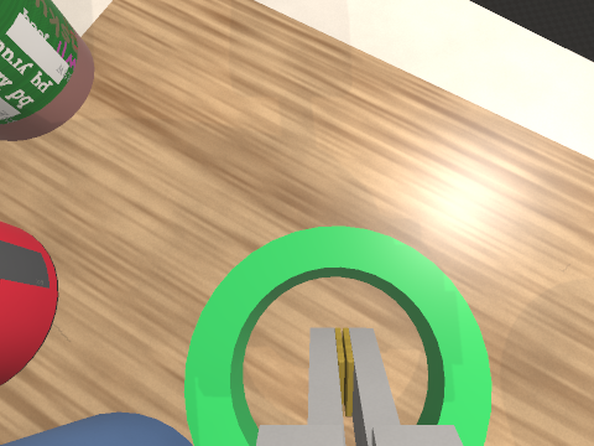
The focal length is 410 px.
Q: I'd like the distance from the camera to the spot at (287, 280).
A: Approx. 15.8cm
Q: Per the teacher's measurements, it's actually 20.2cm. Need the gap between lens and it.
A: 20.2cm
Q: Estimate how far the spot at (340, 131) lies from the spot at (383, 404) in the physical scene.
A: Approx. 16.5cm
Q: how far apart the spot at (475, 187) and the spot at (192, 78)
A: Approx. 19.1cm
